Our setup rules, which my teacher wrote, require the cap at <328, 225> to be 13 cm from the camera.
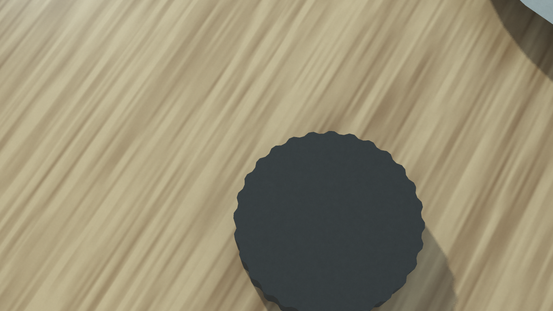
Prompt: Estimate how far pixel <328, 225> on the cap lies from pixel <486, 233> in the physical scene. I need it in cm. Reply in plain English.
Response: Pixel <328, 225> on the cap and pixel <486, 233> are 5 cm apart.

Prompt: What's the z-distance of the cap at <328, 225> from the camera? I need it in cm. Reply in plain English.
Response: The distance between the lens and the cap at <328, 225> is 20 cm.

